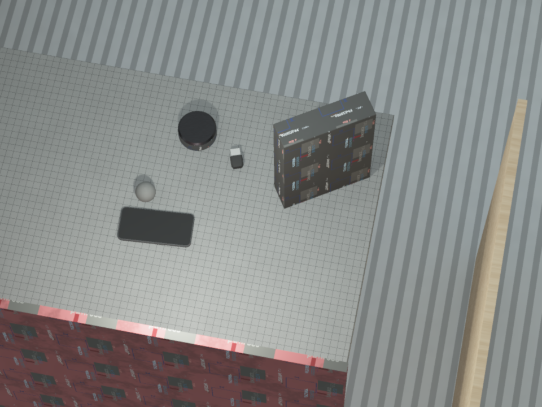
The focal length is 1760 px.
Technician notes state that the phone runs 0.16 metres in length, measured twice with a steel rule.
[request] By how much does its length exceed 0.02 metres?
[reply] 0.14 metres
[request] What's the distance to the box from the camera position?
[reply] 3.61 metres
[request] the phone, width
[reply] 0.08 metres
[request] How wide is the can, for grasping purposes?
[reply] 0.08 metres
